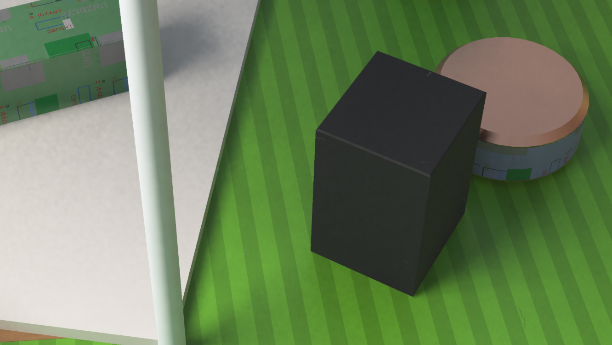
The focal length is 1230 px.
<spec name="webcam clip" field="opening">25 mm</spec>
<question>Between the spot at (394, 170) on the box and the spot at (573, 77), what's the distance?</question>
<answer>164 mm</answer>
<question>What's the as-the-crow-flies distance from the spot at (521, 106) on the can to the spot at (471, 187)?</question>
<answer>50 mm</answer>
